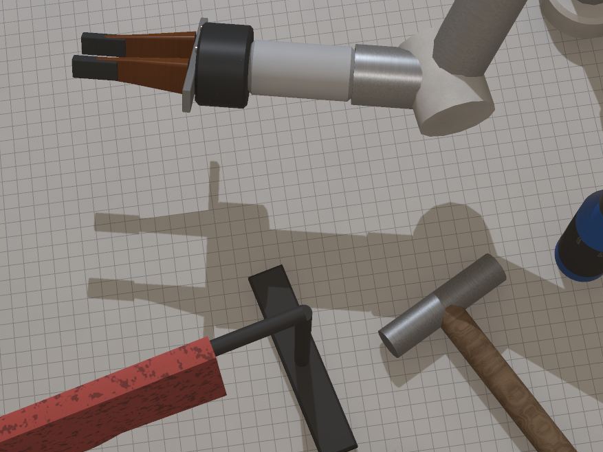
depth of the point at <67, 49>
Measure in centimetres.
114.1

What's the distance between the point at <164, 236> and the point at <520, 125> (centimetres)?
31.7

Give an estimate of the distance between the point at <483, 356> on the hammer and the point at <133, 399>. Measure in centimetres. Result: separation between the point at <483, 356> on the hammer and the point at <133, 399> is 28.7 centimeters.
28.7

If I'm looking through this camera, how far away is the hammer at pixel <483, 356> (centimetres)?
101.6

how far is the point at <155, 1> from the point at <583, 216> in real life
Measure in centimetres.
41.8

